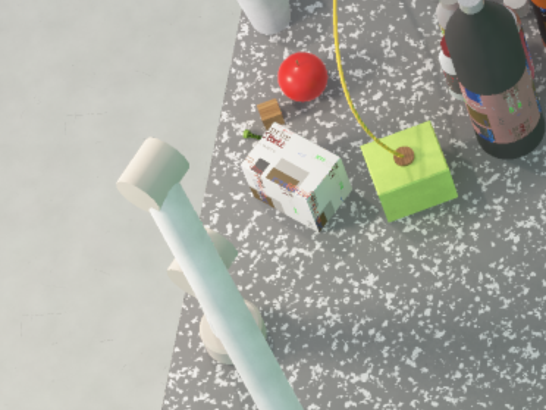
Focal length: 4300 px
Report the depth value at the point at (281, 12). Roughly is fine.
548 cm.
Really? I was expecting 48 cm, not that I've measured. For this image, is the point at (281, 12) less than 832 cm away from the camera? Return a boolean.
True
